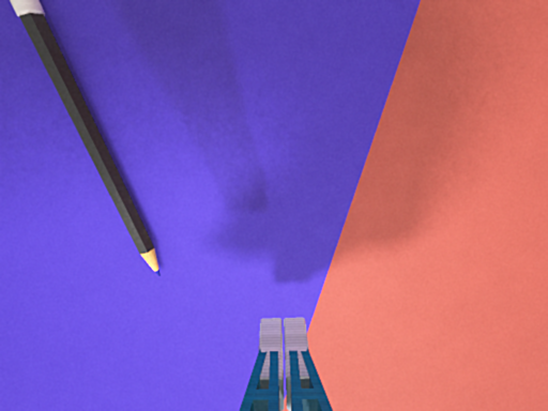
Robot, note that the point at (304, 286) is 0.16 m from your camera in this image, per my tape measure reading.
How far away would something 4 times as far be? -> 0.64 m
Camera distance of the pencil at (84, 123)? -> 0.114 m
